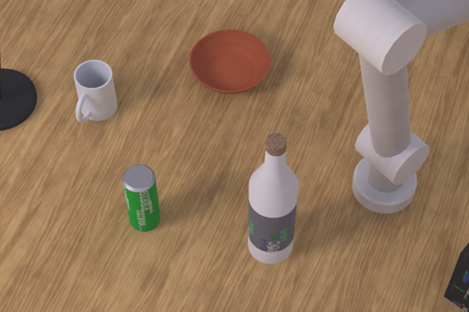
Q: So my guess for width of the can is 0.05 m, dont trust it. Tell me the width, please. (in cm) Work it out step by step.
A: Distance from the camera ≈ 162.1 cm
Edges: (125, 200), (157, 196)
Apparent span = √((157 - 125)² + (200 - 196)²) = 32 px
Focal length ≈ 1000 px
True span = distance from the camera × apparent span / focal length = 162.1 × 32 / 1000 = 5.2 cm
